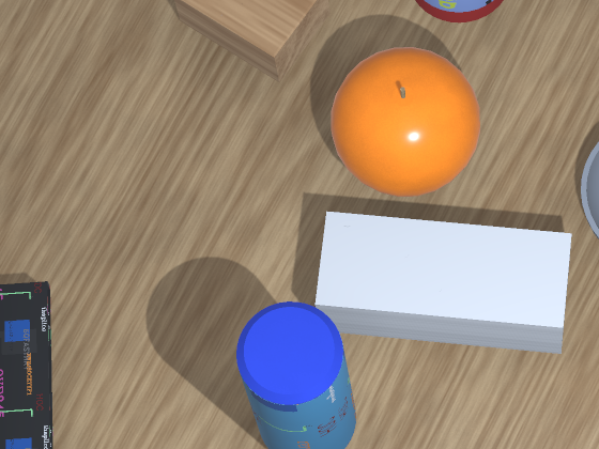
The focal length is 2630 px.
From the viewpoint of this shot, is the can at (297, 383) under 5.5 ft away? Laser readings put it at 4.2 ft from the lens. Yes
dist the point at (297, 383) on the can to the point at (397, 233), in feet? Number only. 0.5
